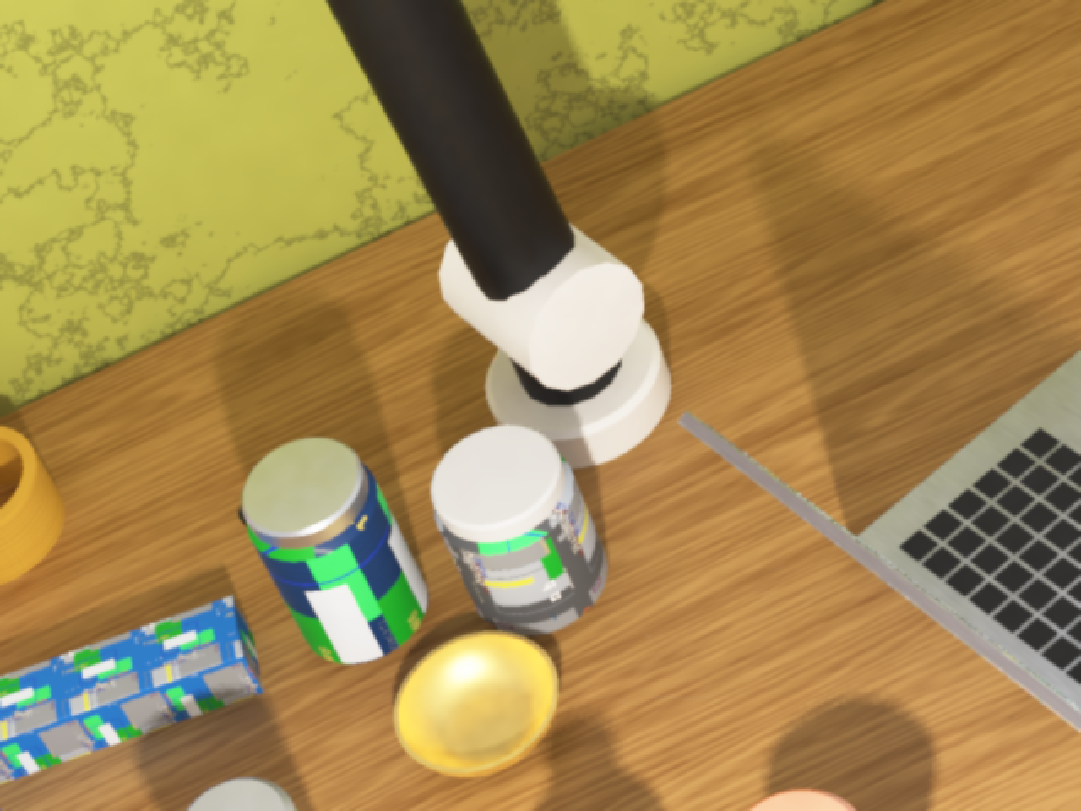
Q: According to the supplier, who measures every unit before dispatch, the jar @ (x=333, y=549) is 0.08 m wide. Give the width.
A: 0.08 m.
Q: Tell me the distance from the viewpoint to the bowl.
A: 1.82 m.
